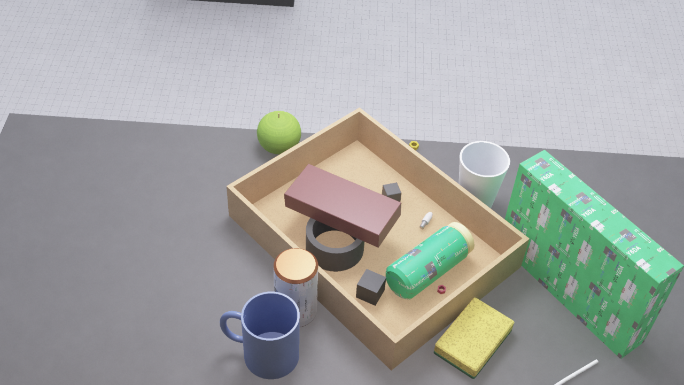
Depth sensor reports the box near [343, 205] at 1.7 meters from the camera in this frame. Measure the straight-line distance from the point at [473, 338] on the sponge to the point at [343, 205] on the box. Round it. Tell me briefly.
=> 0.3 meters
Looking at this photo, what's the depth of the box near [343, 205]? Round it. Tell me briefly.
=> That's 1.7 meters.
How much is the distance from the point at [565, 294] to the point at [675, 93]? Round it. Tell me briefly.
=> Straight line: 2 meters.
